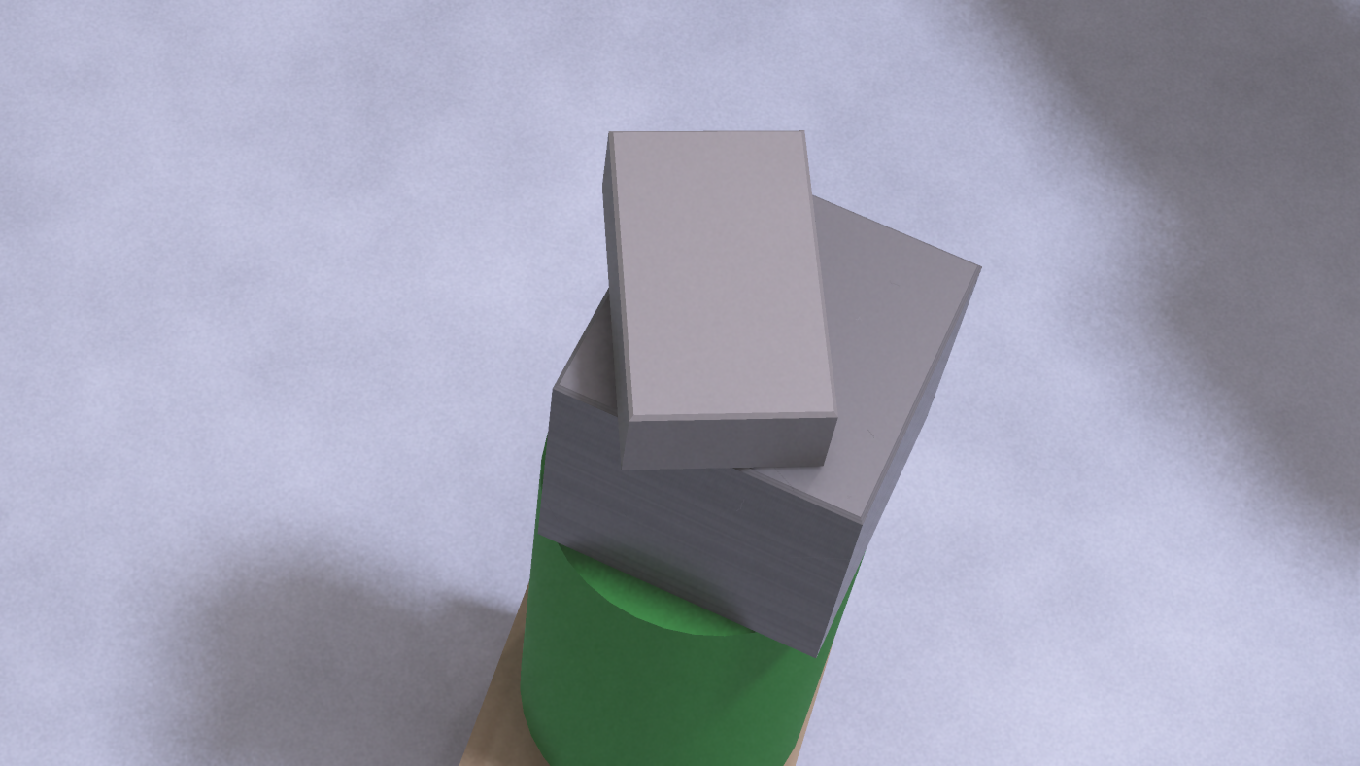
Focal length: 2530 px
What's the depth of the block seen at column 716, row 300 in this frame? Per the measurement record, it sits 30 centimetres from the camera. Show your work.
Distance ≈ 30.0 cm (your figure)
Answer: 30.0 cm
